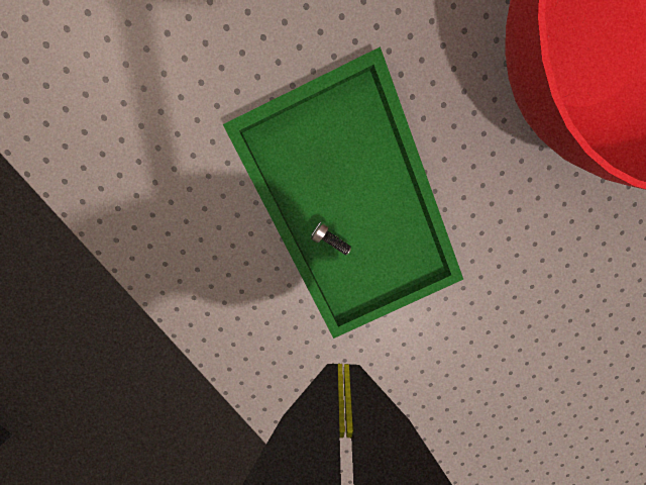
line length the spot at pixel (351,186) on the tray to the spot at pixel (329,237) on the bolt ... 3.9 cm.
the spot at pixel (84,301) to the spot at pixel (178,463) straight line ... 84.4 cm.
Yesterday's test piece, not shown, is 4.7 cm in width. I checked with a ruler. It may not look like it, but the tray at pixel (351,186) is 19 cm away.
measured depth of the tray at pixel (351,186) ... 19 cm.
